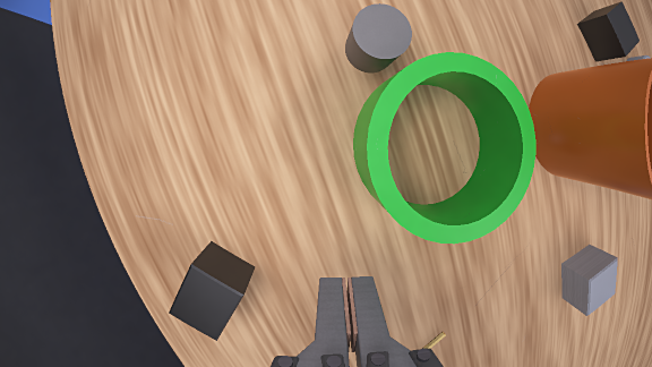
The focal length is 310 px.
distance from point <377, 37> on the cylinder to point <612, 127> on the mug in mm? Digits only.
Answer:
132
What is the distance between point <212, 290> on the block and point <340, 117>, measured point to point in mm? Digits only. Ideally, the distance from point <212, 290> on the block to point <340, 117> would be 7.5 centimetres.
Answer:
123
